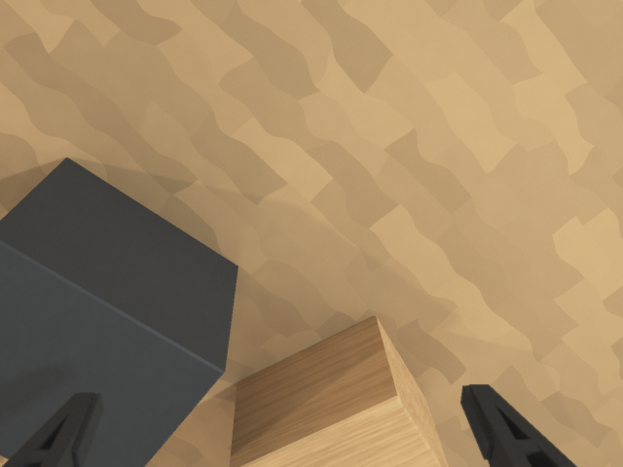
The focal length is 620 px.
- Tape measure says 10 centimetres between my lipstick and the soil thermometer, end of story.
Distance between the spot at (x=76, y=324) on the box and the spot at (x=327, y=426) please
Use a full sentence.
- Measured point to point, the spot at (x=76, y=324) on the box and the spot at (x=327, y=426) are 10.7 centimetres apart.
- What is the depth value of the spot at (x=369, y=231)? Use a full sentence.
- The camera sees the spot at (x=369, y=231) at a depth of 28 centimetres.
